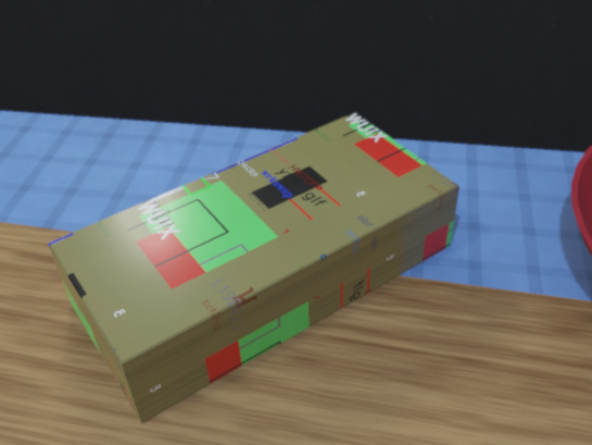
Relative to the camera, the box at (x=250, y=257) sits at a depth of 306 mm.
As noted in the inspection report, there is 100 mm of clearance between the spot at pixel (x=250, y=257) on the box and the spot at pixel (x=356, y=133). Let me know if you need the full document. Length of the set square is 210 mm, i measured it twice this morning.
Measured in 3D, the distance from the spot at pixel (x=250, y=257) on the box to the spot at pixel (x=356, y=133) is 100 mm.
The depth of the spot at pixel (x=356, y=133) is 343 mm.
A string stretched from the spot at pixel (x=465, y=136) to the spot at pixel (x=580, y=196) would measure 291 mm.
